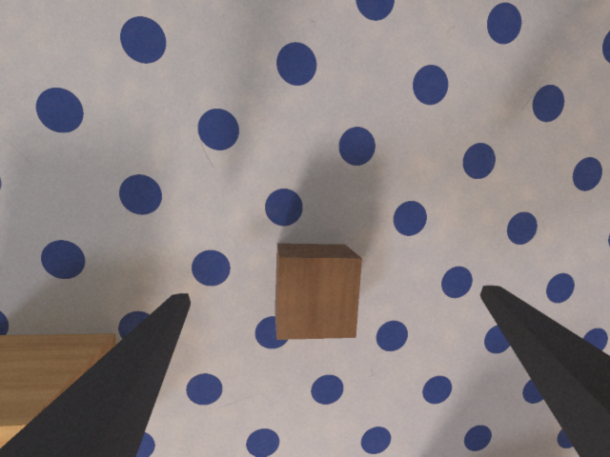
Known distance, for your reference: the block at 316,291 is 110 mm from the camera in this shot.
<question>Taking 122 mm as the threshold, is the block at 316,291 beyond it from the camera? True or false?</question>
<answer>false</answer>
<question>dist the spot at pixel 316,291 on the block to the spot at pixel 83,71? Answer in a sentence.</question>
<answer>I get 118 mm.</answer>
